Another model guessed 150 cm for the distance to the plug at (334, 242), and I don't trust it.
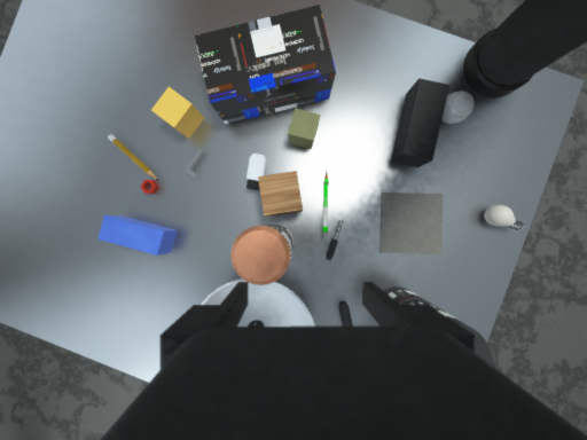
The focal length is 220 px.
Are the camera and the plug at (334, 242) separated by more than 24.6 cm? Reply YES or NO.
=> YES.
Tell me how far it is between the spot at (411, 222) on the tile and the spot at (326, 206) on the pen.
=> Looks like 12.6 cm.
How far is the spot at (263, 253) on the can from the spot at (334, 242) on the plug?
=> Straight line: 14.8 cm.
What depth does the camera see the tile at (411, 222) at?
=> Roughly 31.7 cm from the viewpoint.
